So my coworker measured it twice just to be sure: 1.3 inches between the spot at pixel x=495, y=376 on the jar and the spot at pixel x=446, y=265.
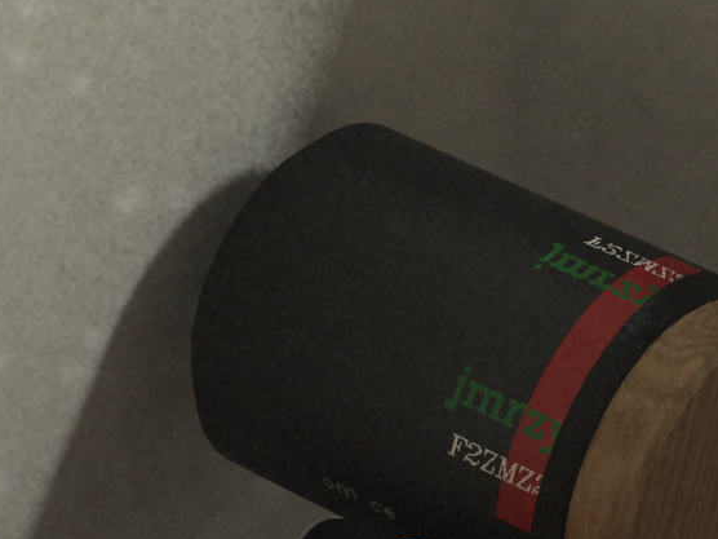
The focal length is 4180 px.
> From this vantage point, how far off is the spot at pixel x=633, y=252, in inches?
The depth is 39.3 inches.
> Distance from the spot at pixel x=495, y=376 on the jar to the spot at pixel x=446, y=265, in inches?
1.3 inches
